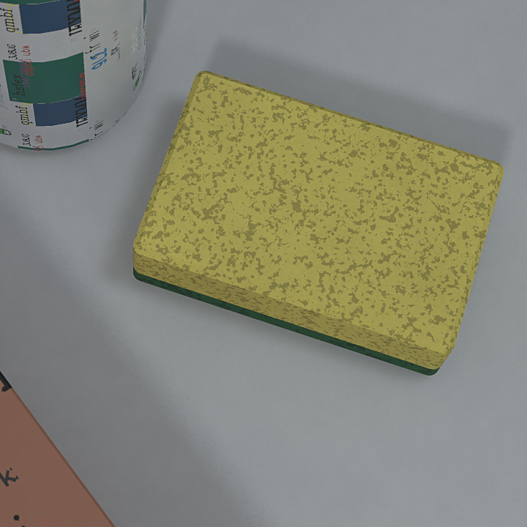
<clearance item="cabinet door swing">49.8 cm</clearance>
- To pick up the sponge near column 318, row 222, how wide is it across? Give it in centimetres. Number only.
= 6.8
